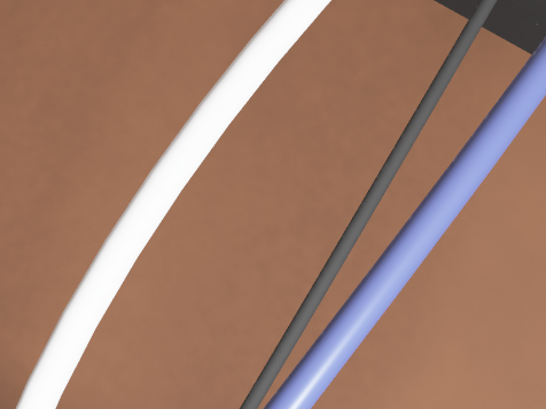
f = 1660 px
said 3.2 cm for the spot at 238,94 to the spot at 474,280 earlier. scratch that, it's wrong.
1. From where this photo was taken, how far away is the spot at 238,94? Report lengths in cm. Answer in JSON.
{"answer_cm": 41}
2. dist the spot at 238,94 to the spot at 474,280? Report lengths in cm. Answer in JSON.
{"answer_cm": 21.4}
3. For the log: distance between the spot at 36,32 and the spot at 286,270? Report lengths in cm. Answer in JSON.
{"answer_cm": 13.1}
